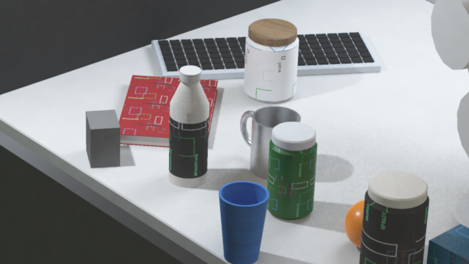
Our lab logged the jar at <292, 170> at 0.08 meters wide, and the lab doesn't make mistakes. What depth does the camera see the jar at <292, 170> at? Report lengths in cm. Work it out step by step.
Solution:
Actual span = 8.0 cm (your figure)
Endpoints: (268, 169), (315, 172)
Span in pixels = √((315 − 268)² + (172 − 169)²) = 47 px
Focal length ≈ 1770 px
Distance from the camera = focal length × actual span ÷ span in pixels = 1770 × 8.0 ÷ 47 = 301.3 cm
